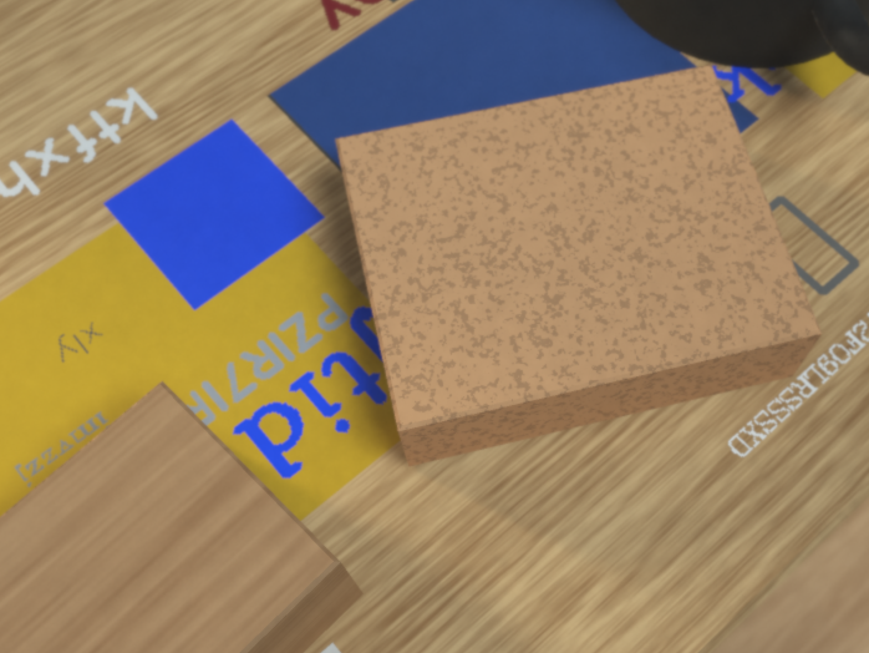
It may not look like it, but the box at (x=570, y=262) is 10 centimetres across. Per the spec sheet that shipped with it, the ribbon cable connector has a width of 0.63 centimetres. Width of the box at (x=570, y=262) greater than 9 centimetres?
Yes.
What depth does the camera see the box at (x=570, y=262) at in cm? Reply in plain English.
The camera is 24 centimetres from the box at (x=570, y=262).
